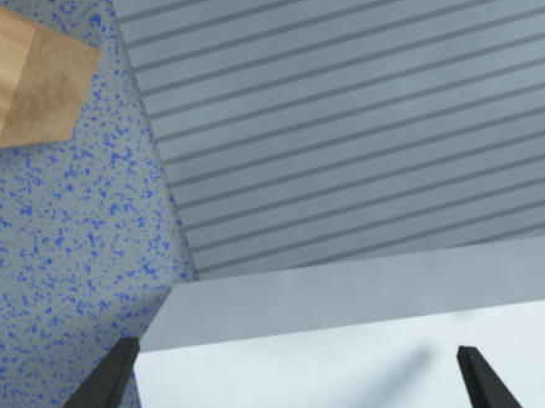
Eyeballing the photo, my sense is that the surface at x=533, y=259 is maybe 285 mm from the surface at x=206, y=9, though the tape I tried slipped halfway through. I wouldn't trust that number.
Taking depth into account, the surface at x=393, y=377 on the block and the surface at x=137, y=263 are 104 mm apart.
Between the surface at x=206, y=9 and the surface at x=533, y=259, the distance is 138 mm.
